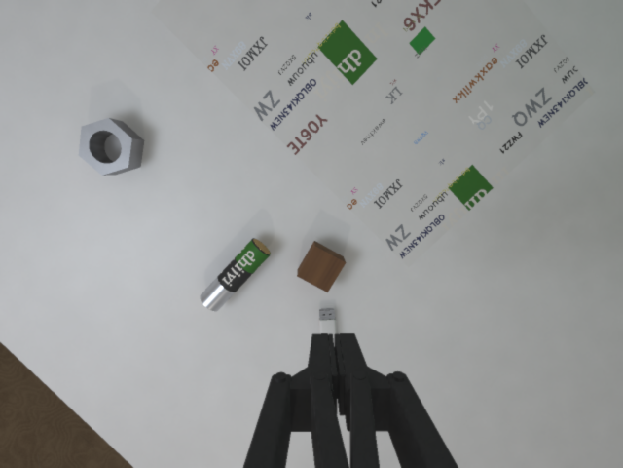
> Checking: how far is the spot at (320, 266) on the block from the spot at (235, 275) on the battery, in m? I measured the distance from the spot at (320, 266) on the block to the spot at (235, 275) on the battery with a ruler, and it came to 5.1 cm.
I get 0.051 m.
